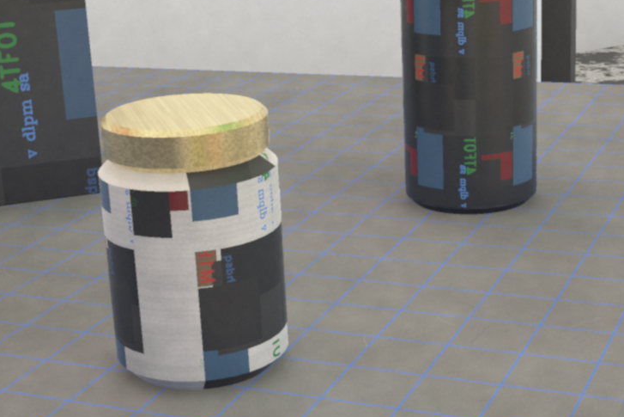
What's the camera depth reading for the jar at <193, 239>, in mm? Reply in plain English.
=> Close to 458 millimeters.
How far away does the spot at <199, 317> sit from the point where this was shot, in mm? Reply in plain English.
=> I'd estimate 466 millimeters.
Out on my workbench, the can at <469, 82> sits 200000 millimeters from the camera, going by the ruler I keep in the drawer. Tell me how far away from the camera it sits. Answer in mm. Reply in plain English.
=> 200000 millimeters can't be right. It looks like about 636 millimeters.
